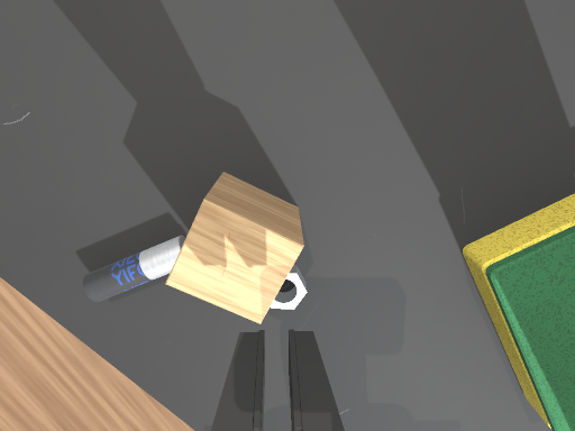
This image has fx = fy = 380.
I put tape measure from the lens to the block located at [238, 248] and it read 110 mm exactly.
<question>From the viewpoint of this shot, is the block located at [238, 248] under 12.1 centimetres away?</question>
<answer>Yes.</answer>
